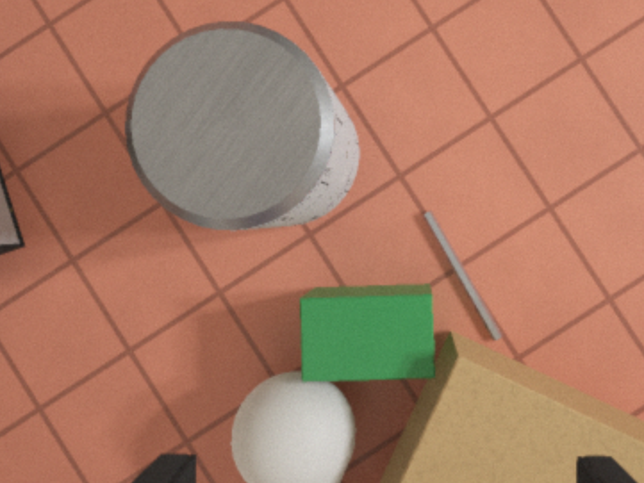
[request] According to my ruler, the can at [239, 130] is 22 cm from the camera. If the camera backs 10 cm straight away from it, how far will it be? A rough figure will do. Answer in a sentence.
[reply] Going by the figure you gave, it's 32 cm.
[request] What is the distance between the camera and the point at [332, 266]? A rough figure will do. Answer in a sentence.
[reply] The distance from the camera to the point at [332, 266] is 33 cm.
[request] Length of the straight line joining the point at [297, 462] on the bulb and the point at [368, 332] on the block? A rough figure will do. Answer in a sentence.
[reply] A string stretched from the point at [297, 462] on the bulb to the point at [368, 332] on the block would measure 6 cm.
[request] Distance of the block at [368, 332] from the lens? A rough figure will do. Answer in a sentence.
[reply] The scene depth at the block at [368, 332] is 28 cm.
